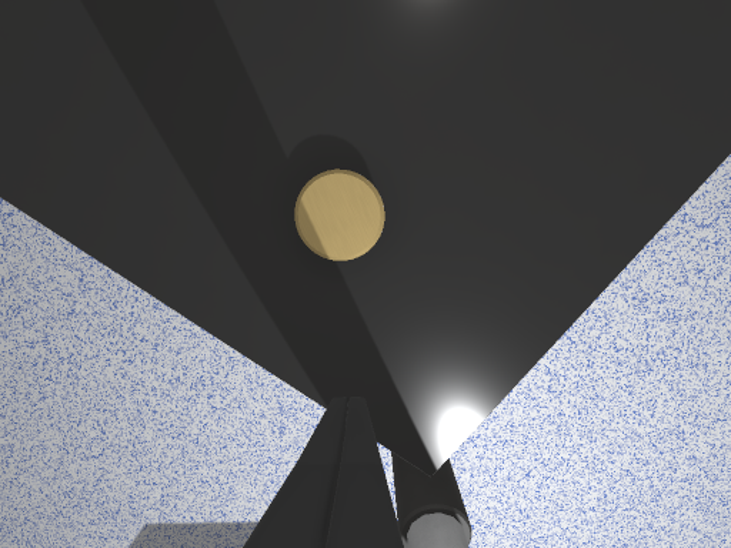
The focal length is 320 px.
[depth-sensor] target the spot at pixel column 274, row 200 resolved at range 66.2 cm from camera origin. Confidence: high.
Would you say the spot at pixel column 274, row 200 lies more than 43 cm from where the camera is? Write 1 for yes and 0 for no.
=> 1
